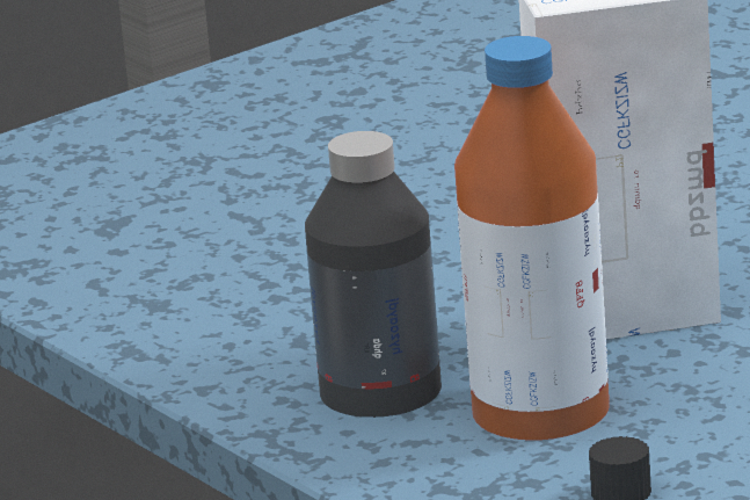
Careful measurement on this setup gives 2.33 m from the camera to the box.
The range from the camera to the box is 2.33 m.
